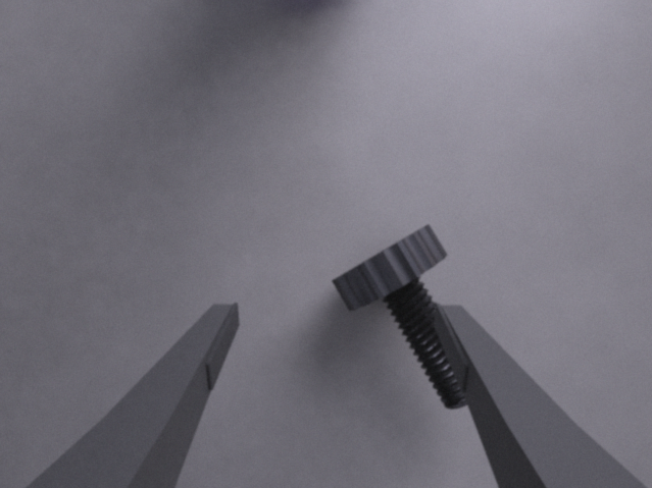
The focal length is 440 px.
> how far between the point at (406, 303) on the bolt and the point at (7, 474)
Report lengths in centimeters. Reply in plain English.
The distance is about 19.9 cm.
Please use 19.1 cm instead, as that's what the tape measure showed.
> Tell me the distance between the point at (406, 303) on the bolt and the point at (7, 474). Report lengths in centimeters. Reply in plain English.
It comes to 19.1 cm.
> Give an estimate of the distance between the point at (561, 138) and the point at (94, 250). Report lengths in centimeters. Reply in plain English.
Straight line: 22.6 cm.
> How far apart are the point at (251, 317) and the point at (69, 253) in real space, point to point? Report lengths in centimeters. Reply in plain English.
I get 8.9 cm.
